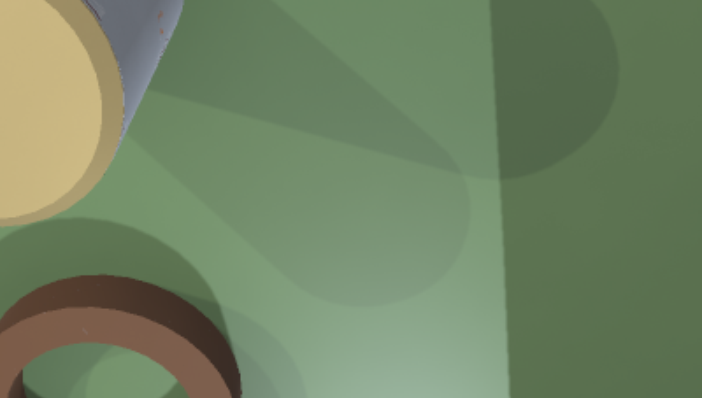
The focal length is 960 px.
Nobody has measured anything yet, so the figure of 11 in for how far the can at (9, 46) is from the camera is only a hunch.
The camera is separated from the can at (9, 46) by 7.9 in.
